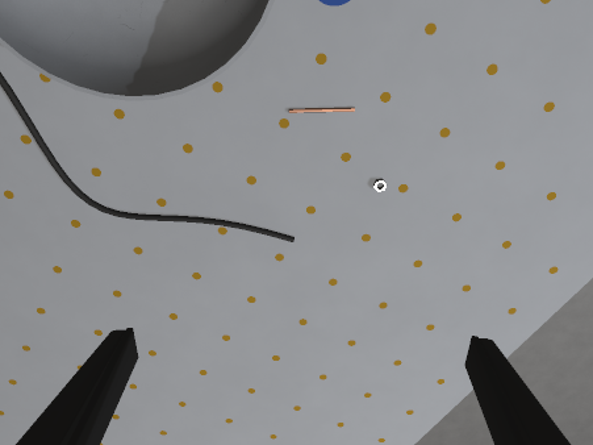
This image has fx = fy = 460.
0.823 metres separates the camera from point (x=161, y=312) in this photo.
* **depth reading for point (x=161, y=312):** 0.823 metres.
